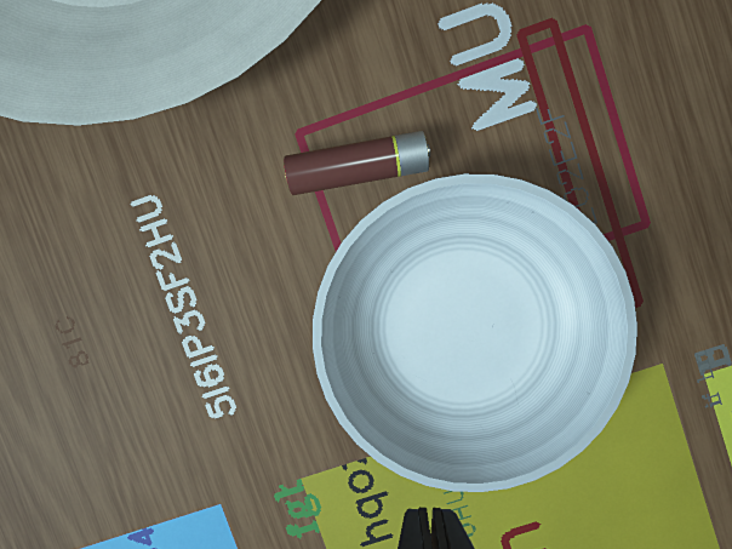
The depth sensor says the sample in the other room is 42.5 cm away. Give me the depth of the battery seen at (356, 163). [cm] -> 16.6 cm
